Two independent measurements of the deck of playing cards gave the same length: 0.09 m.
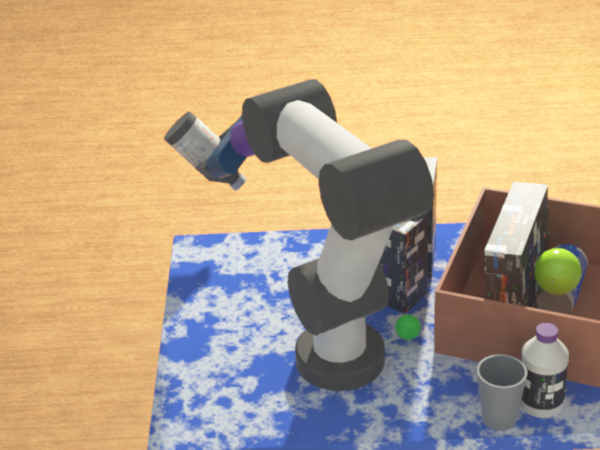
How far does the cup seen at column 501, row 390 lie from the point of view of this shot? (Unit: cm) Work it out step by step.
Physical span ≈ 10.7 cm
Edge pixels: (501, 354), (501, 430)
Apparent span = 430 - 354 = 76 px
Focal length ≈ 1240 px
Depth = focal length * physical span / apparent span = 1240 * 10.7 / 76 = 174.6 cm
